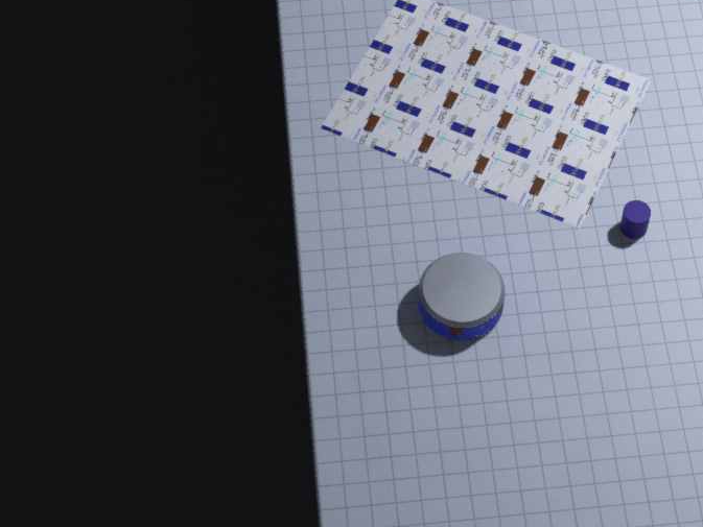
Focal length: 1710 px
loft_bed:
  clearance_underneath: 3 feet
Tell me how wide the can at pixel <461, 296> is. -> 0.3 feet
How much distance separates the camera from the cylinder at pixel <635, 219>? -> 5.7 feet
